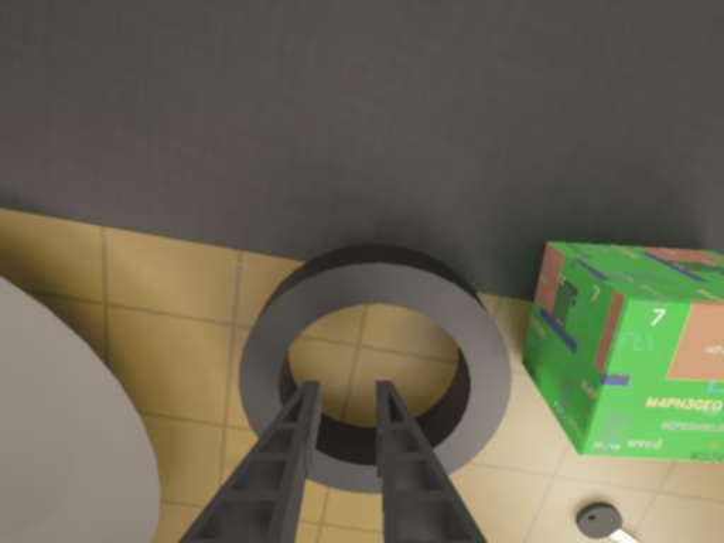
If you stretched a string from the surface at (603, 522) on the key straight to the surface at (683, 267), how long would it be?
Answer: 150 mm
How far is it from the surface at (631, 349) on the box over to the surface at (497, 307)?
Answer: 61 mm
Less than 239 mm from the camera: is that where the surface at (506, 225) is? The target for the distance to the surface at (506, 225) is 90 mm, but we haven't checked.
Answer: yes
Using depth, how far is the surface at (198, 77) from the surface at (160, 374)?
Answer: 128 mm
